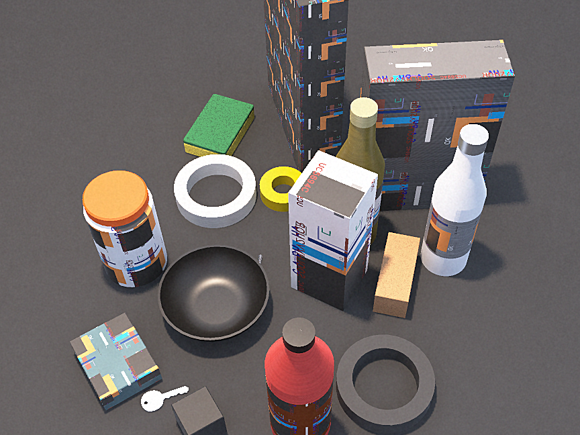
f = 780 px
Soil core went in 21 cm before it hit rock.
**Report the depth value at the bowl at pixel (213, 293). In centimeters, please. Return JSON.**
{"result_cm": 97.8}

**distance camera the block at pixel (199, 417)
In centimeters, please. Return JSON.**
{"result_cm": 83.9}

